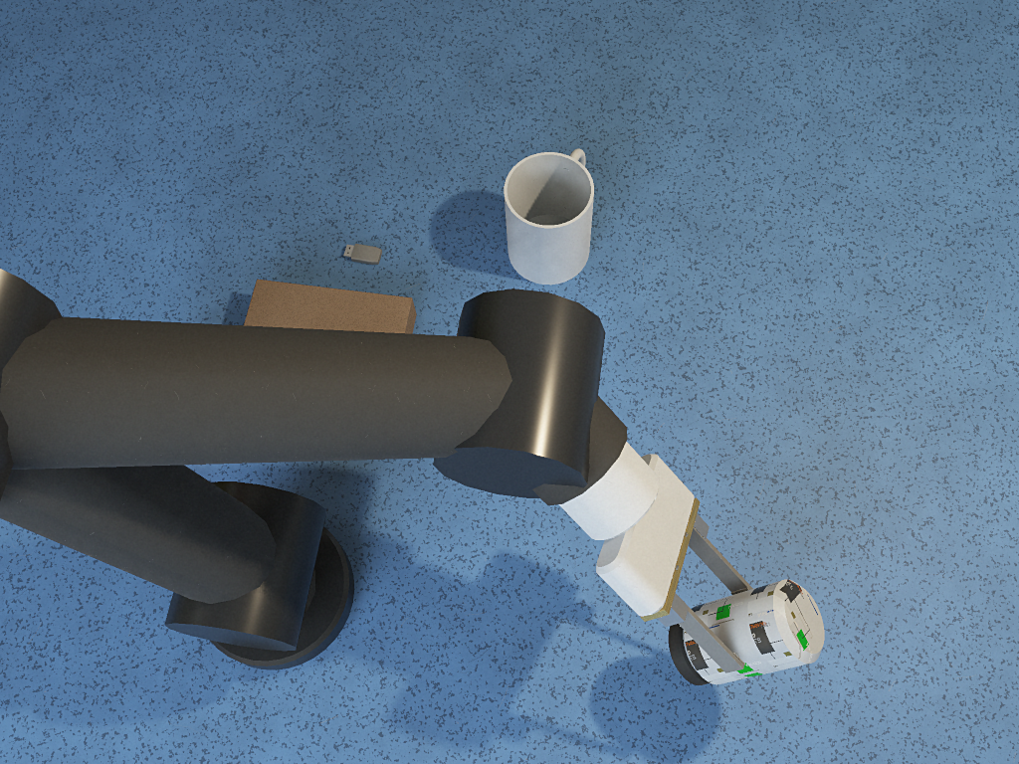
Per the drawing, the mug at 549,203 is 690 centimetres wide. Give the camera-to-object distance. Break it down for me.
690 centimetres can't be right, so I'll go by the picture.
True span ~ 8.4 cm
Endpoints: (505, 220), (591, 214)
Span in the image = sqrt((591 - 505)**2 + (220 - 214)**2) = 86 px
Focal length ~ 1000 px
Distance = focal length * true span / span in the image = 1000 * 8.4 / 86 = 97.7 cm
